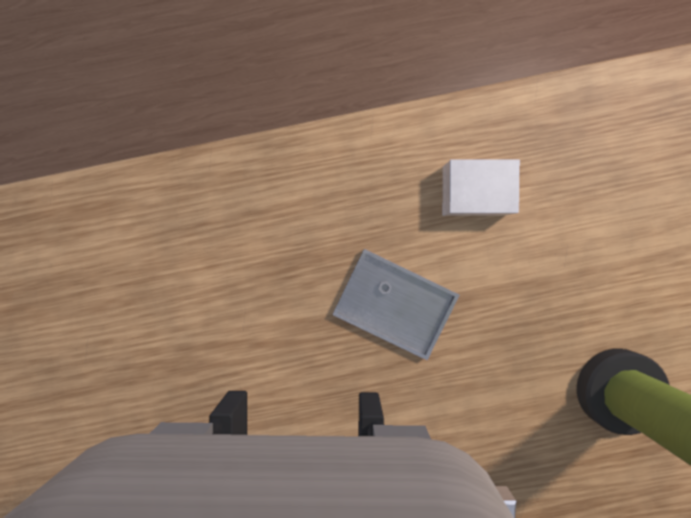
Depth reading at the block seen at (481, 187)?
approximately 38.1 centimeters
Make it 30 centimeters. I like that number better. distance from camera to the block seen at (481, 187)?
approximately 38.1 centimeters
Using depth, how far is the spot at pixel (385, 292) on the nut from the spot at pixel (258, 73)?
approximately 92.7 centimeters
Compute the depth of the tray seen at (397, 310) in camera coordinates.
approximately 41.4 centimeters
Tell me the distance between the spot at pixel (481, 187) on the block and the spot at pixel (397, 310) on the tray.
approximately 15.6 centimeters
